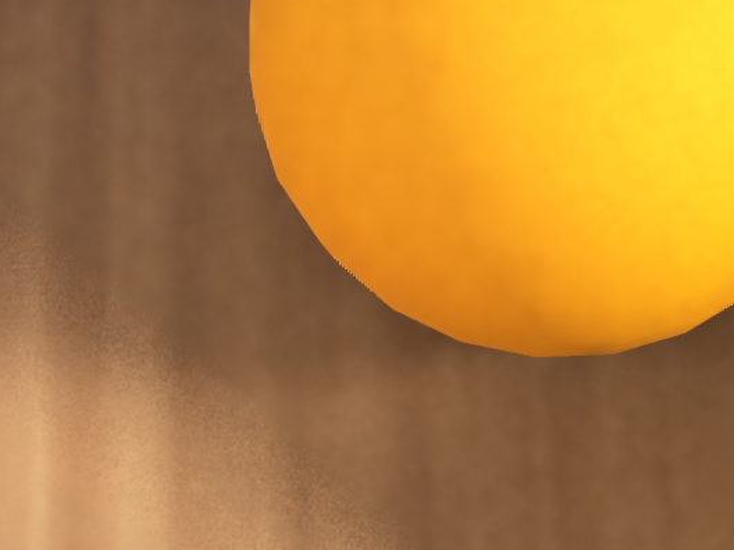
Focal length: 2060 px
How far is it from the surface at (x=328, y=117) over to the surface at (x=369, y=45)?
0.9 cm
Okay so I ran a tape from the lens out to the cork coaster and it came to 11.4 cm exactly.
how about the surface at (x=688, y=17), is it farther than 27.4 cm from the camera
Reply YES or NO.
NO
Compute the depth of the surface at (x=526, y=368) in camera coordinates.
24.2 cm
